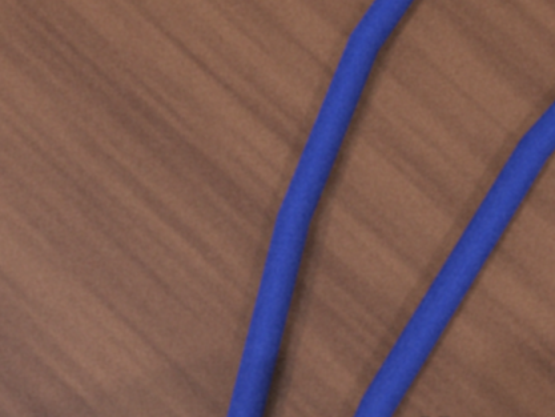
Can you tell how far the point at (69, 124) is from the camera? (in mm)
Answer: Depth: 144 mm.
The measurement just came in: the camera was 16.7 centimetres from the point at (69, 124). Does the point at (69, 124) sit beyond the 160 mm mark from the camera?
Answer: yep
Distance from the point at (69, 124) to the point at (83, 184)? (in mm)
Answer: 13 mm
